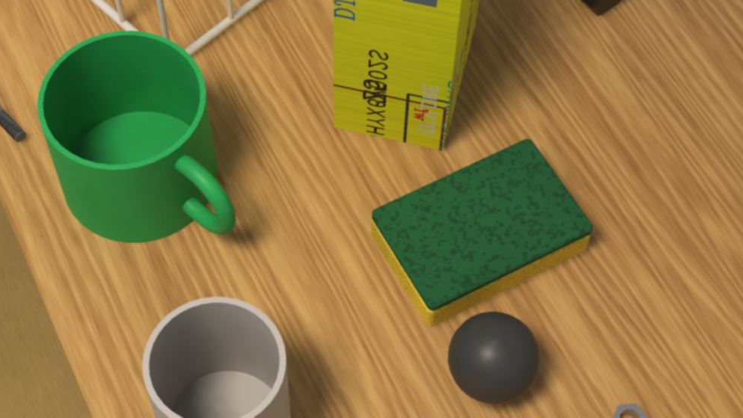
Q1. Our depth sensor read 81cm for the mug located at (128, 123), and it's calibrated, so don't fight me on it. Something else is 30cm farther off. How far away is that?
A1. 111cm.

